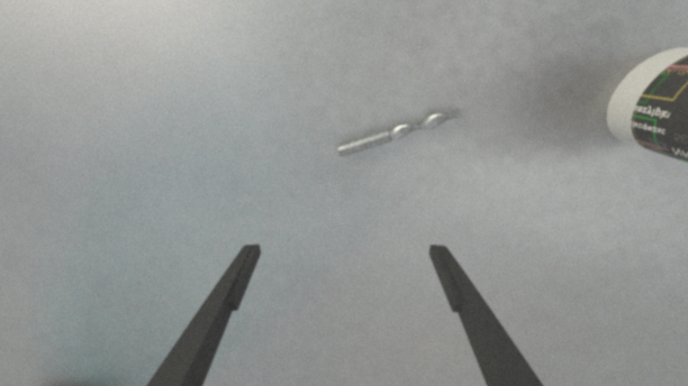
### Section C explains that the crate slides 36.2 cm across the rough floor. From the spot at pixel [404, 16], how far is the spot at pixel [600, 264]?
about 21.4 cm

